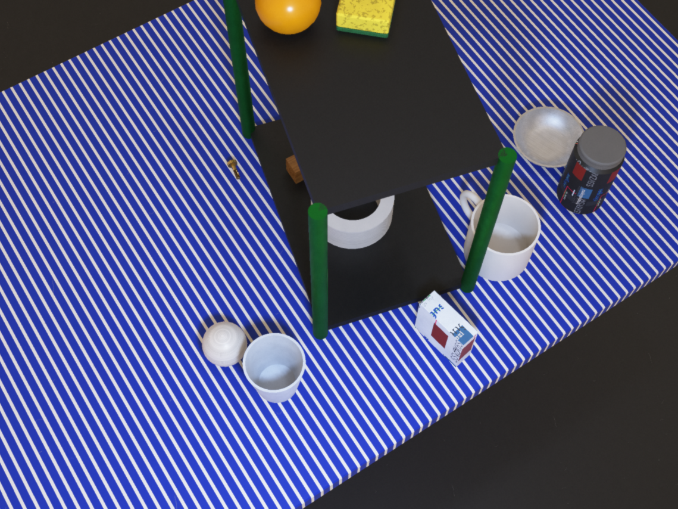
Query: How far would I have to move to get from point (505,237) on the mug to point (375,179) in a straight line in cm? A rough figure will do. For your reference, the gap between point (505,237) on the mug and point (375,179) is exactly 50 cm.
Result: 50
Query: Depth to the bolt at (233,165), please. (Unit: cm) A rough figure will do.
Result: 174
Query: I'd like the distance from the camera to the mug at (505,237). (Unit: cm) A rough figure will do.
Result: 169
